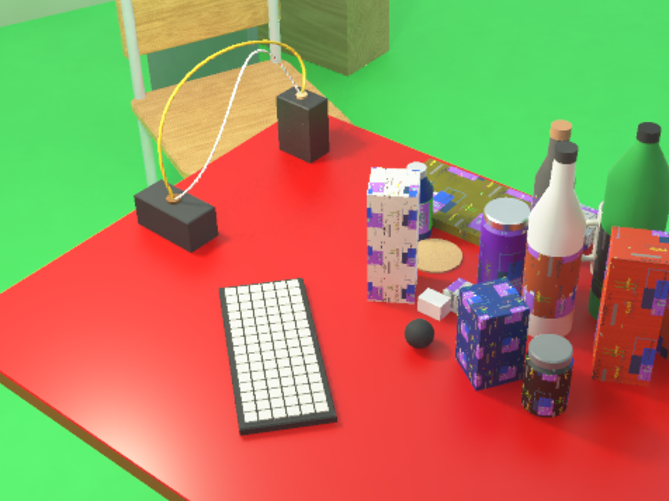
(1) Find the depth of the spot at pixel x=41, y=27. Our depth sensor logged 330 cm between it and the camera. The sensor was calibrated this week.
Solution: 330 cm
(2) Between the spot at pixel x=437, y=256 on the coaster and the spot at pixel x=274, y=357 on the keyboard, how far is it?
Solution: 27 cm
